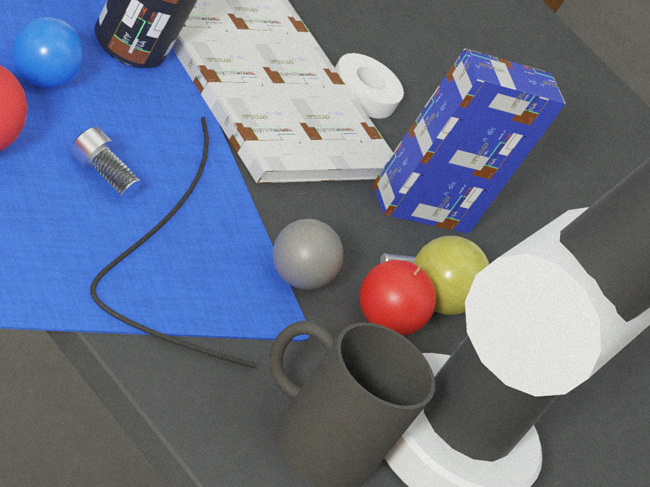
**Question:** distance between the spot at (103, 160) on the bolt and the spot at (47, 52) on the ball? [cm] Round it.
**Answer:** 10 cm

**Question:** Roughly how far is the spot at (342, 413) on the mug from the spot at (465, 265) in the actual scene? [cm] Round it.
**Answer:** 26 cm

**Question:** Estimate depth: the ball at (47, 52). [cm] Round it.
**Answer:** 134 cm

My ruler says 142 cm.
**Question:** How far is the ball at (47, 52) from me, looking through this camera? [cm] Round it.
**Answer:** 142 cm

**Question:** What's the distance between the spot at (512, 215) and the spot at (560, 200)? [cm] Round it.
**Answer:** 9 cm

